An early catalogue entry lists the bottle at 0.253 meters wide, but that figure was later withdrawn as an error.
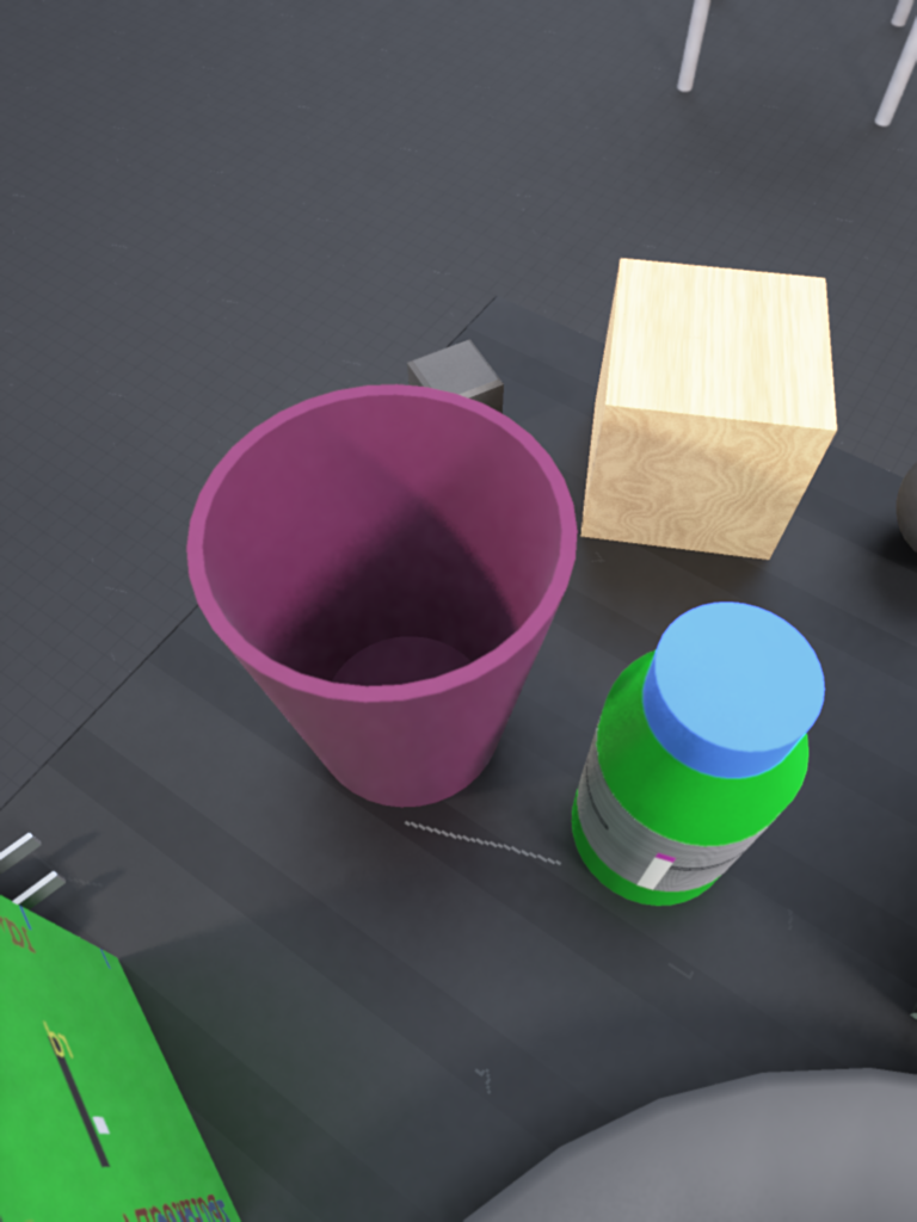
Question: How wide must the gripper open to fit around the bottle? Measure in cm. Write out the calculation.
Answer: Distance from the camera ≈ 18.0 cm
Edges: (617, 679), (769, 824)
Span in the image = √((769 - 617)² + (824 - 679)²) = 210 px
Focal length ≈ 890 px
Physical span = distance from the camera × span in the image / focal length = 18.0 × 210 / 890 = 4.2 cm
